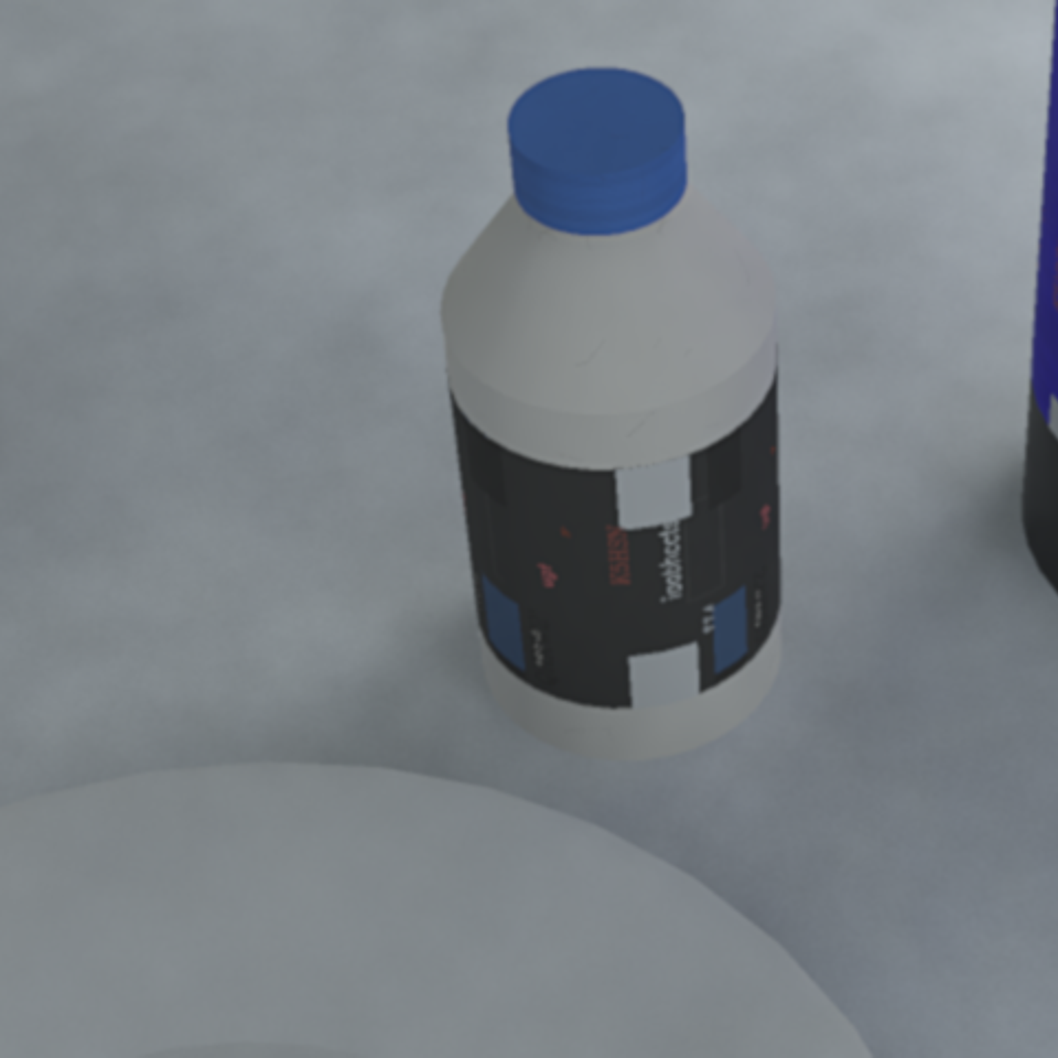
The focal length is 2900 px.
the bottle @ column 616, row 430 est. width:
0.058 m
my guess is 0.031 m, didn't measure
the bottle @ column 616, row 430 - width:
0.058 m
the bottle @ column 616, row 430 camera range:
0.496 m
